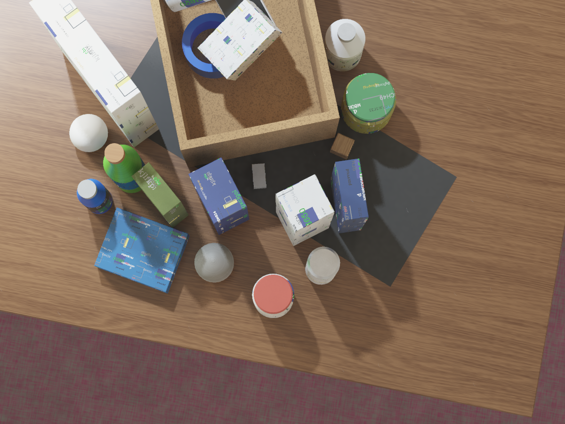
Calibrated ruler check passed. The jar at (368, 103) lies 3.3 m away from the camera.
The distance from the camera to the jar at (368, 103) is 3.3 m.
